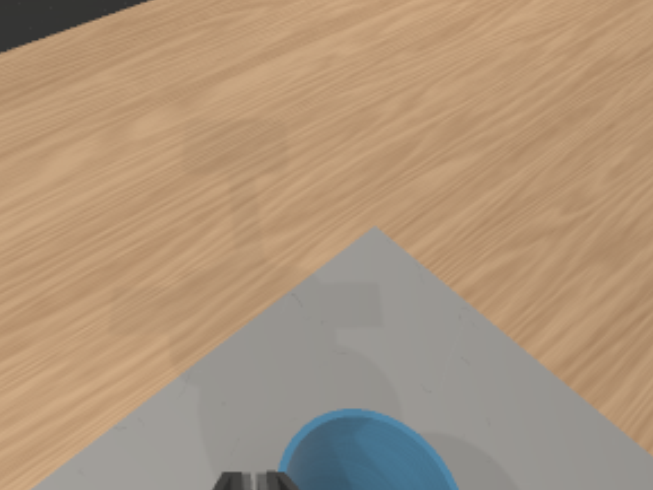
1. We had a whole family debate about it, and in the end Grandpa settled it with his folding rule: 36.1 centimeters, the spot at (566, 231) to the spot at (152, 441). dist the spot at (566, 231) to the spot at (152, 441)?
36.1 centimeters.
